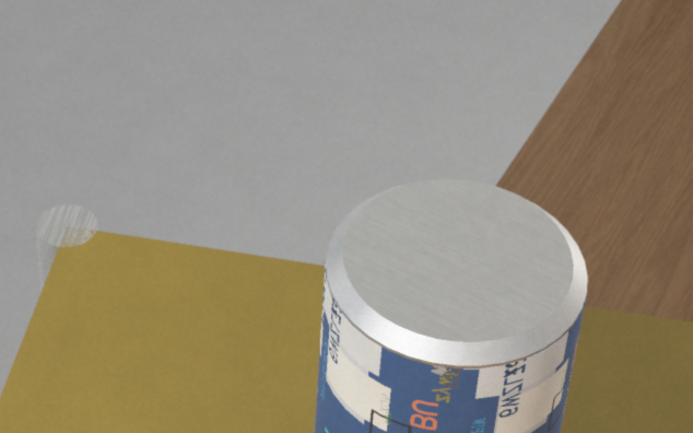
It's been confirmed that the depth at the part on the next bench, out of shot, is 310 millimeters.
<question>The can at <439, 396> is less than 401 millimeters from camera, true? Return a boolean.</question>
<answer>False</answer>
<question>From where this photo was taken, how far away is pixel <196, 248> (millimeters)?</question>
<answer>665</answer>
